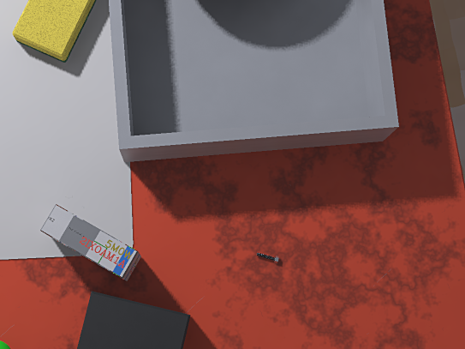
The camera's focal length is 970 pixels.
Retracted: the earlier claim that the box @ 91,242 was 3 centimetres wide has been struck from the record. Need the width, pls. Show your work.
Depth: about 88.3 cm
Edges: (83, 256), (98, 229)
Span in pixels = sqrt((98 - 83)^2 + (256 - 229)^2) = 31 px
Actual span = depth * span in pixels / focal length = 88.3 * 31 / 970 = 2.8 cm
